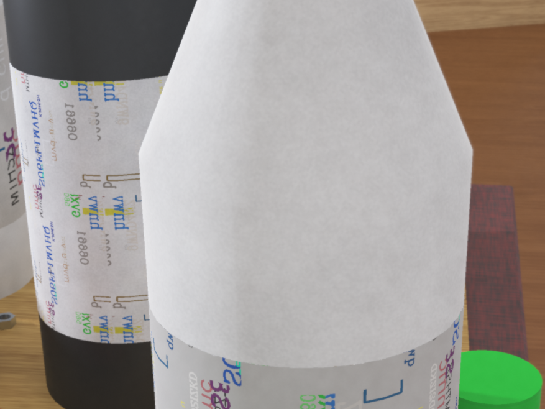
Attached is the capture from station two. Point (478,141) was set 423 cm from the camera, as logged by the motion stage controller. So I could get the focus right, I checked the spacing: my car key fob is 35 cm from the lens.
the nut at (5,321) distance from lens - 77.2 cm
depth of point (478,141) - 423 cm
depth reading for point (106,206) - 60.7 cm
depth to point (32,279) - 85.1 cm
